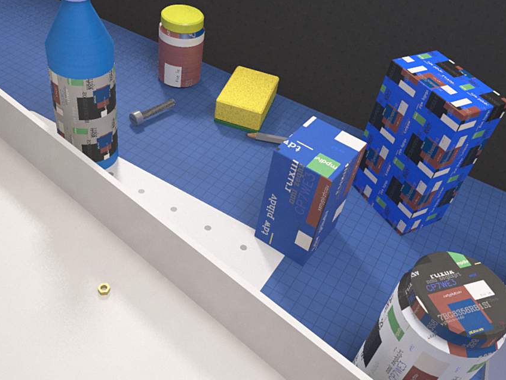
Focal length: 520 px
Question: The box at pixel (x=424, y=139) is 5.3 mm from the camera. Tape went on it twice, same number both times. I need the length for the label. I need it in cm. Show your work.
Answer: 5.3 mm can't be right, so I'll go by the picture.
Distance from the camera ≈ 56.1 cm
Edge pixels: (375, 209), (459, 67)
Apparent span = √((459 − 375)² + (209 − 67)²) = 165 px
True span = distance from the camera × apparent span ÷ focal length = 56.1 × 165 ÷ 520 = 17.8 cm
